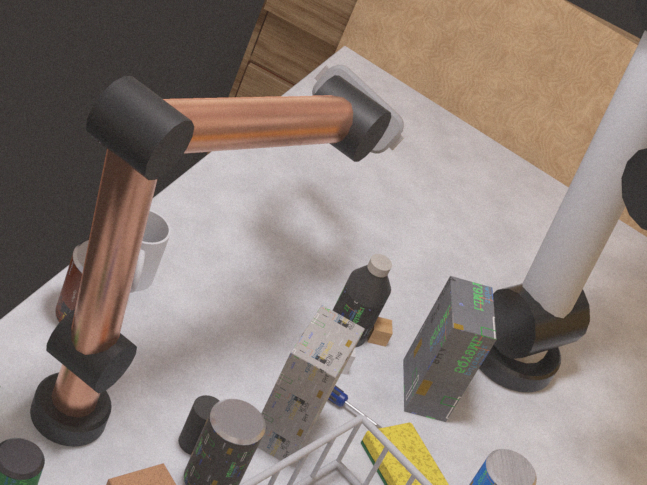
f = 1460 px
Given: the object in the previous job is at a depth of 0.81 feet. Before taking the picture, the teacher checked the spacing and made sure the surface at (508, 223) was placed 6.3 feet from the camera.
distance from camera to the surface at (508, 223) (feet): 6.3
